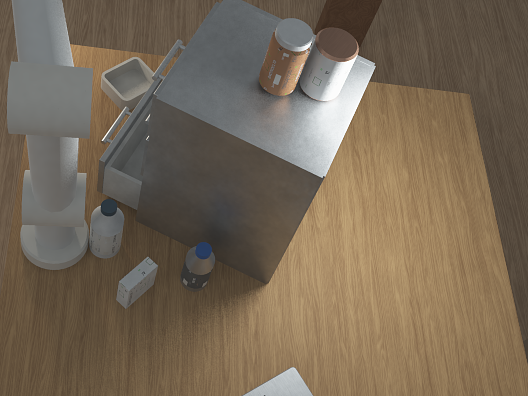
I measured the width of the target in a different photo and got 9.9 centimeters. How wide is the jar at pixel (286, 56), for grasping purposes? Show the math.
Distance: about 125.9 cm
Opposite edges: (267, 50), (304, 63)
Apparent size = sqrt((304 - 267)^2 + (63 - 50)^2) = 39 px
Focal length: about 780 px
Physical size = distance * apparent size / focal length = 125.9 * 39 / 780 = 6.3 cm
